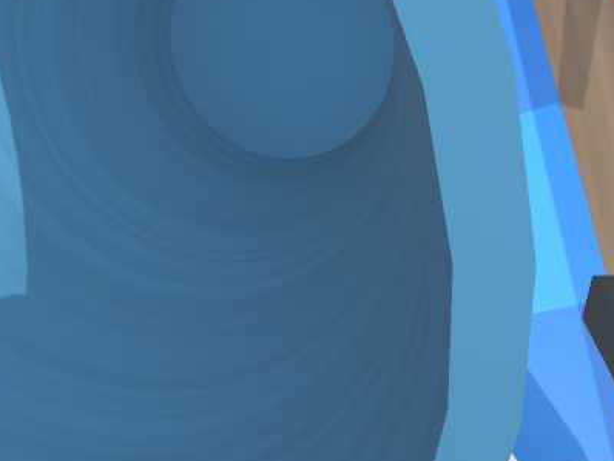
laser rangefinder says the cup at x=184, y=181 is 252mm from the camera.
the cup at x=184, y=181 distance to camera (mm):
252
